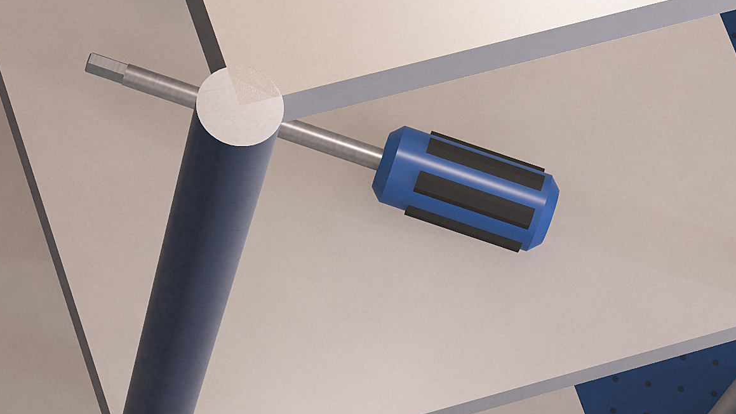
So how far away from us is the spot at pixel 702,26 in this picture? About 79.5 cm from the camera.
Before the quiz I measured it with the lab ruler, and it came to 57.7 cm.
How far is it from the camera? 57.7 cm.
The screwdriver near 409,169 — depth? The depth is 53.9 cm.
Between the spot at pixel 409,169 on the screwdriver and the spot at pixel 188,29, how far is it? It comes to 5.4 cm.
